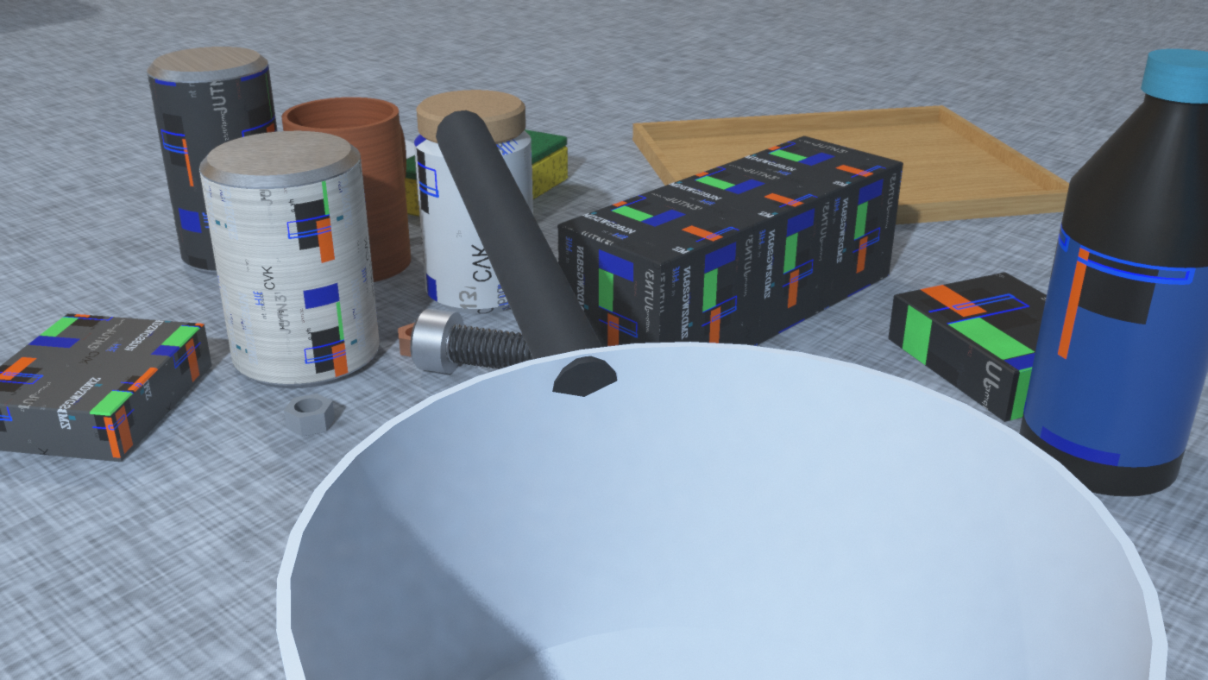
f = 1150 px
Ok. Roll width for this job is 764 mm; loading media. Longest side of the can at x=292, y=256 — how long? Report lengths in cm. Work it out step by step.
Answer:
Depth ≈ 55.8 cm
Opposite edges: (275, 132), (312, 387)
Size in the image = √((312 − 275)² + (387 − 132)²) = 258 px
Actual size = depth × size in the image / focal length = 55.8 × 258 / 1150 = 12.5 cm
